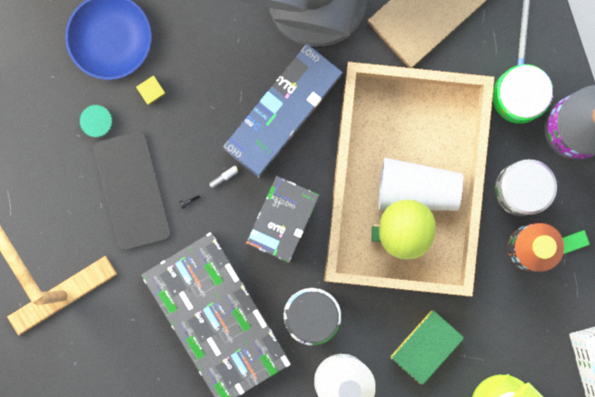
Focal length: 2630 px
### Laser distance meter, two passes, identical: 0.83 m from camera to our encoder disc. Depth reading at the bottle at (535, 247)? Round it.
3.5 m

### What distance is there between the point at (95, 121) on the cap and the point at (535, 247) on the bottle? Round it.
0.6 m

